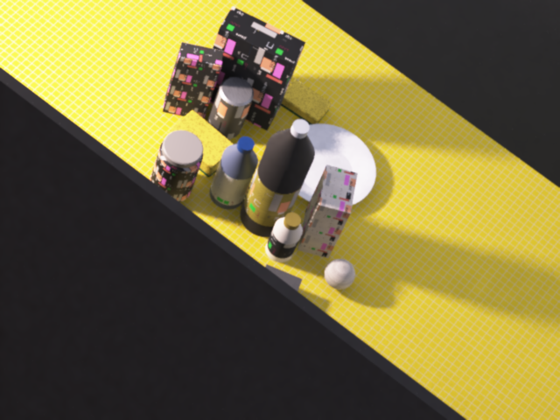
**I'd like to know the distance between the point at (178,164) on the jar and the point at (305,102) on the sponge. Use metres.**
approx. 0.4 m

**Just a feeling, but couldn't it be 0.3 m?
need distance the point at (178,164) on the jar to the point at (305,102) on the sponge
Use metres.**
approx. 0.4 m

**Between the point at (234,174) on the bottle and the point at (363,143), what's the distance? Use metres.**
approx. 0.3 m

